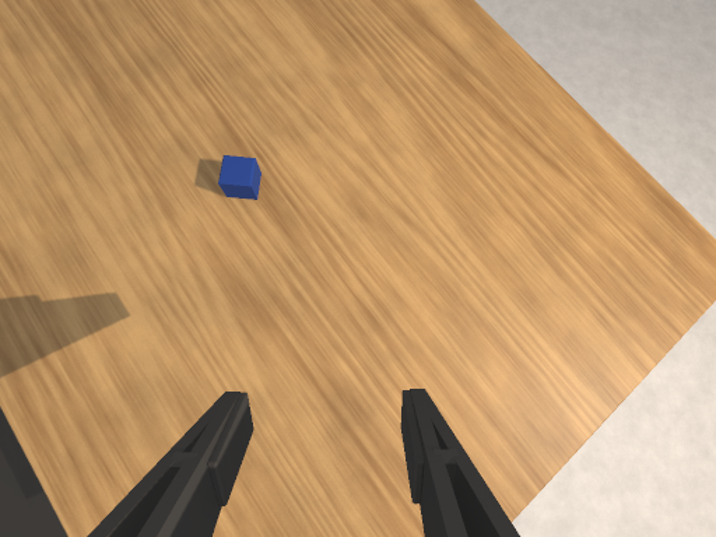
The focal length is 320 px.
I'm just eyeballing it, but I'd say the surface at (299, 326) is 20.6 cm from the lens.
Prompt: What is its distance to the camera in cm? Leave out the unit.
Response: 23.3

